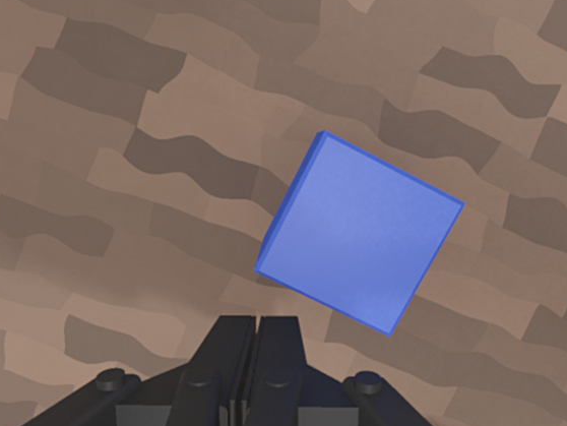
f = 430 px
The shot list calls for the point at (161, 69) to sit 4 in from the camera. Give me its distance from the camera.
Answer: 4.6 in
